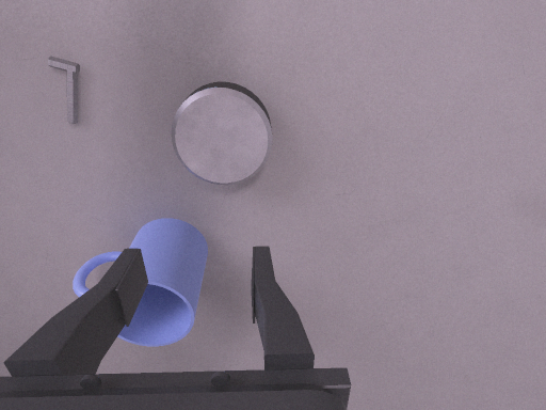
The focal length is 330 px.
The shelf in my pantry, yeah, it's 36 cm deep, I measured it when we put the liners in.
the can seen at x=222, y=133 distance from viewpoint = 27.4 cm
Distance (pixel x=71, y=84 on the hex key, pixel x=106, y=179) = 9.1 cm
